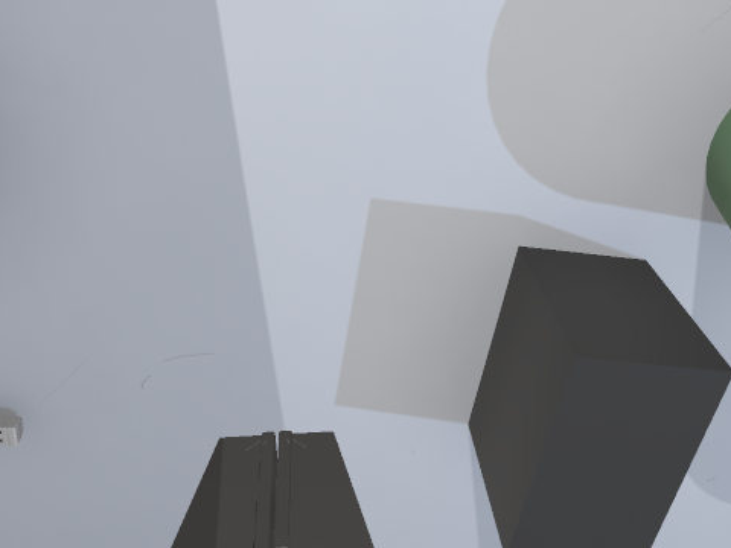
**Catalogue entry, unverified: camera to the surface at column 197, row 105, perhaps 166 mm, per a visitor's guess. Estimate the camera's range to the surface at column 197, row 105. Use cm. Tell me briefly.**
That's 22.6 centimeters.

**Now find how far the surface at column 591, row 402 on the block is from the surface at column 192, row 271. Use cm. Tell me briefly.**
Roughly 12.7 centimeters in a straight line.

